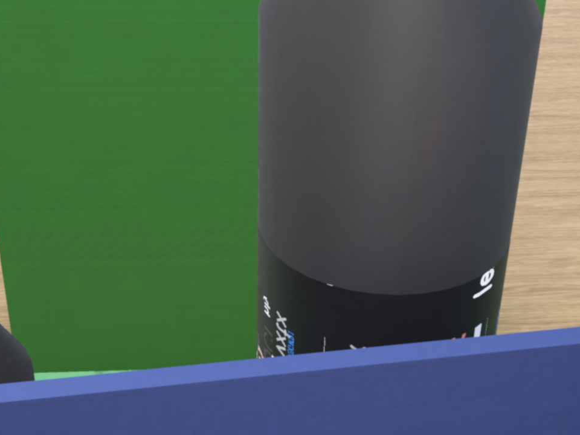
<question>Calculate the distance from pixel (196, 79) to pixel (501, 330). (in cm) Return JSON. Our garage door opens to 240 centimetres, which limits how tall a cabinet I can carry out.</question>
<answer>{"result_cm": 73.5}</answer>
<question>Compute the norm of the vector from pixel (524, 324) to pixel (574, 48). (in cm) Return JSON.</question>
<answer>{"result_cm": 129.1}</answer>
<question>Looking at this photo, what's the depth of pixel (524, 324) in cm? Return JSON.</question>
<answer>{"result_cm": 185.6}</answer>
